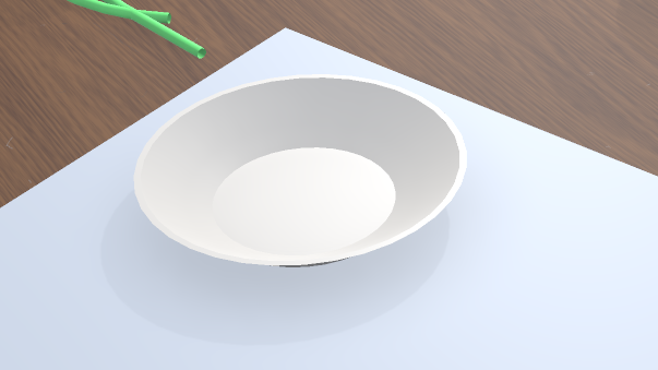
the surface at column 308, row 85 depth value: 0.94 m.
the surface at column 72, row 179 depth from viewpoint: 0.93 m.
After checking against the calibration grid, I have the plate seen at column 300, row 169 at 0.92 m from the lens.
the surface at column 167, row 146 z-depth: 0.91 m.
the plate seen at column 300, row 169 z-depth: 0.92 m.
